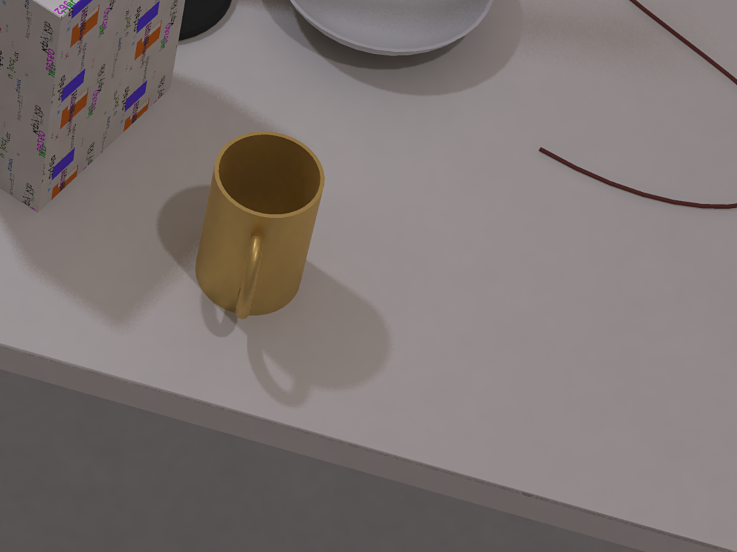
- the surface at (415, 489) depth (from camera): 2.95 m
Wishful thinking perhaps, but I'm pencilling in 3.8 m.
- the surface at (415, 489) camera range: 2.95 m
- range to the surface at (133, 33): 2.05 m
